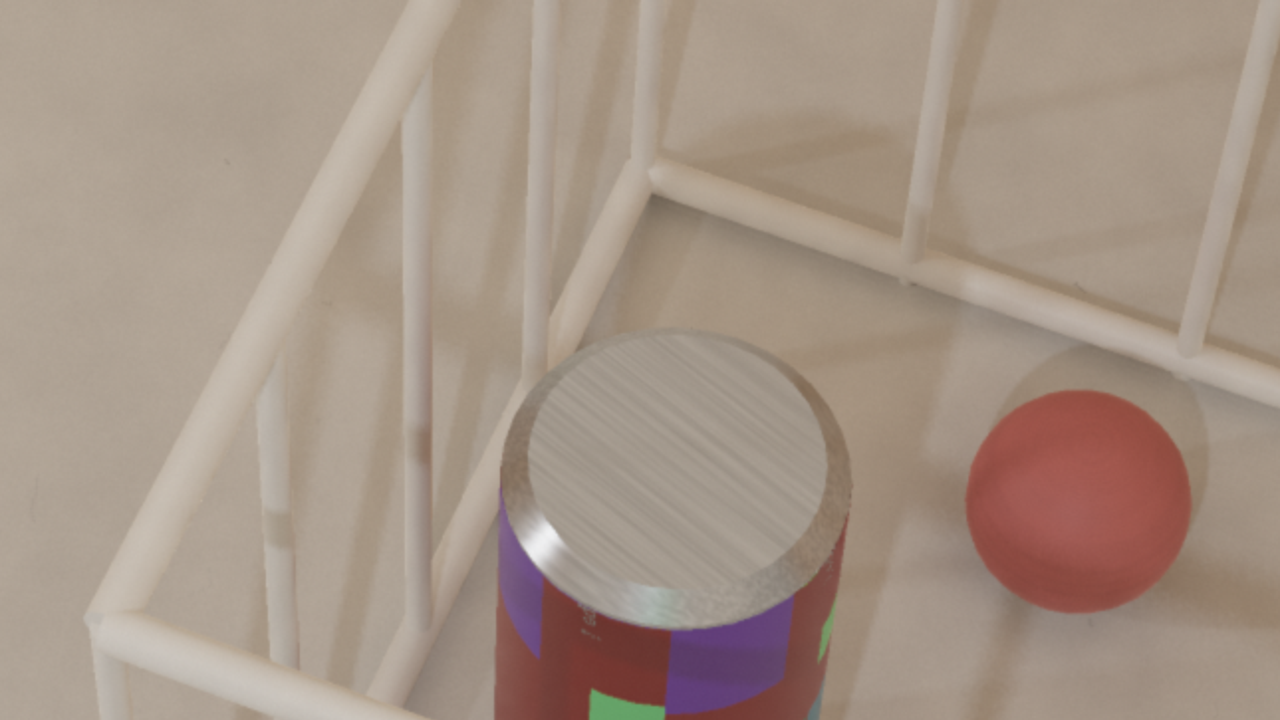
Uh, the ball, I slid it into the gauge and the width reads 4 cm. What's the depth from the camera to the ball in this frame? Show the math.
Real span ≈ 4.0 cm, as given
Edge pixels: (998, 421), (1157, 580)
Span in pixels = √((1157 − 998)² + (580 − 421)²) = 225 px
Focal length ≈ 4830 px
Depth = focal length × real span ÷ span in pixels = 4830 × 4.0 ÷ 225 = 85.9 cm
